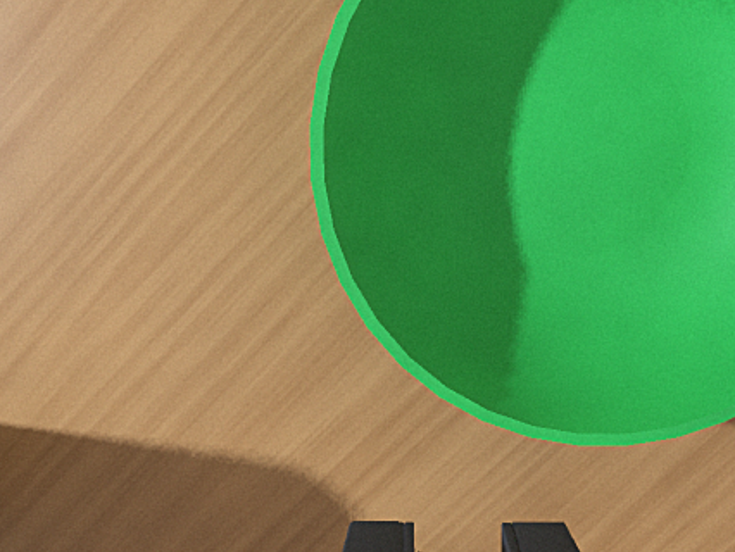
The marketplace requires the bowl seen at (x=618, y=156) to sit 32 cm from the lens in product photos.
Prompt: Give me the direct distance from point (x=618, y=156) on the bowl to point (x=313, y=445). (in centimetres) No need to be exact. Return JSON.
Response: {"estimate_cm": 12}

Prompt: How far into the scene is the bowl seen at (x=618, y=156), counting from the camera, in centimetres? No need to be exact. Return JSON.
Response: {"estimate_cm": 24}

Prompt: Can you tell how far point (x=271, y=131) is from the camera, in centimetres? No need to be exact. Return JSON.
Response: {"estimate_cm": 25}

